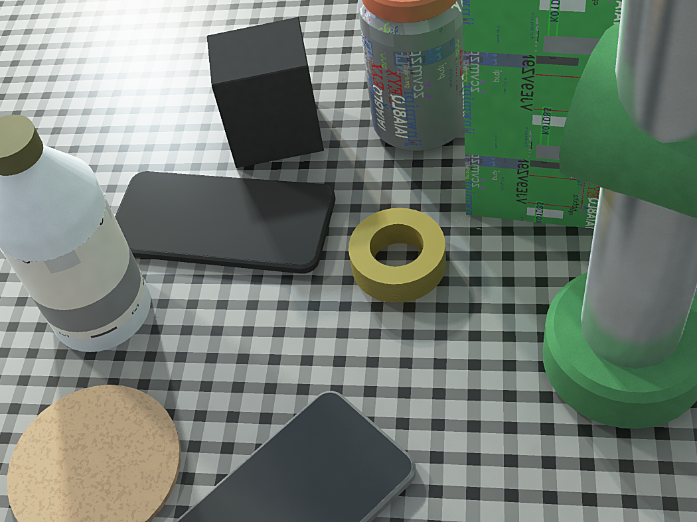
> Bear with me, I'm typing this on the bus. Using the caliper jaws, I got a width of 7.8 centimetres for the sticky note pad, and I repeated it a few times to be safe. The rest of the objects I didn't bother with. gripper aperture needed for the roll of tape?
5.6 centimetres
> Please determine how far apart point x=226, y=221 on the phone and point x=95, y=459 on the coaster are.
17.3 centimetres
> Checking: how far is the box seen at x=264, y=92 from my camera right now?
60.3 centimetres
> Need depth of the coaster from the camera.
53.2 centimetres
